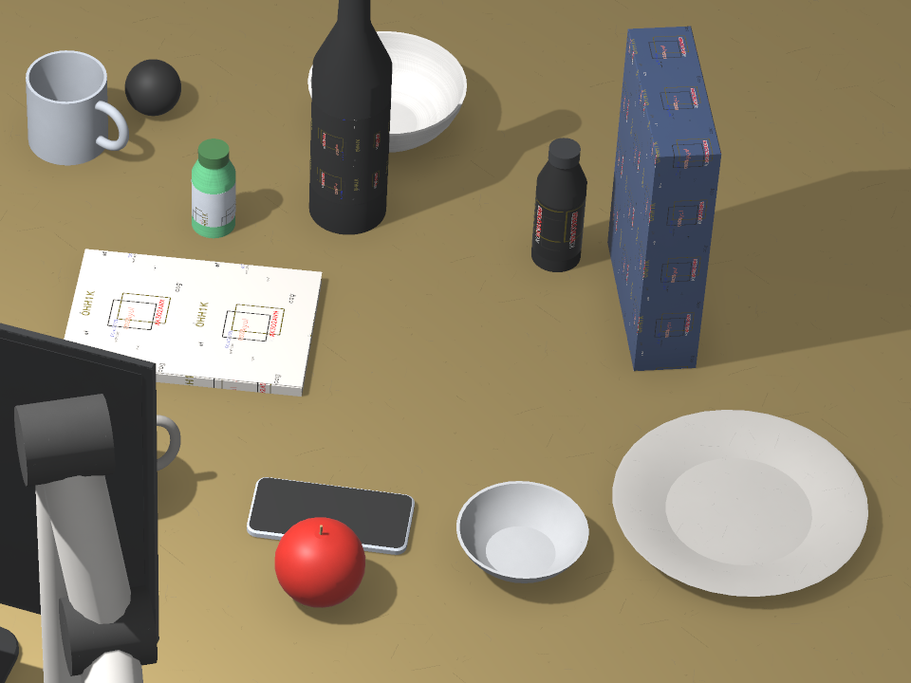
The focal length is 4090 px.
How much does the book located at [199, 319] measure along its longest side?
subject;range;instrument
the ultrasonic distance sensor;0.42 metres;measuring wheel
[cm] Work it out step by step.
Depth ≈ 388.4 cm
Edges: (70, 310), (311, 334)
Size in pixels = √((311 - 70)² + (334 - 310)²) = 242 px
Actual size = depth · size in pixels / focal length = 388.4 · 242 / 4090 = 23.0 cm
